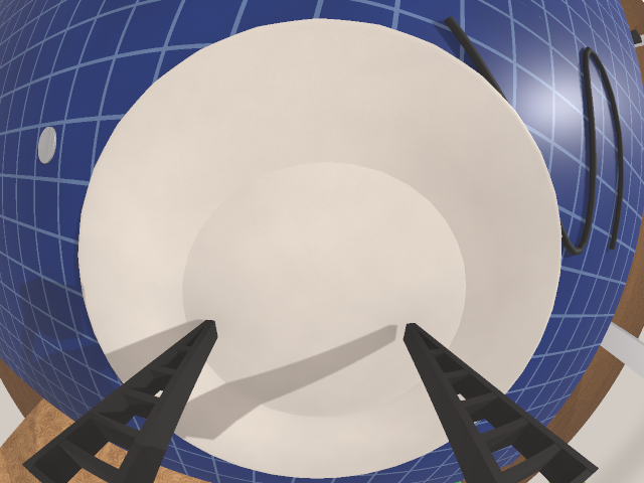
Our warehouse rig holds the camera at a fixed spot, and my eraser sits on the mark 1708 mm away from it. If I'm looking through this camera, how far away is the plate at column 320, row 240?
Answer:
105 mm
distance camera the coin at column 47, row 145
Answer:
87 mm
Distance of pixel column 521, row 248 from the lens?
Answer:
98 mm
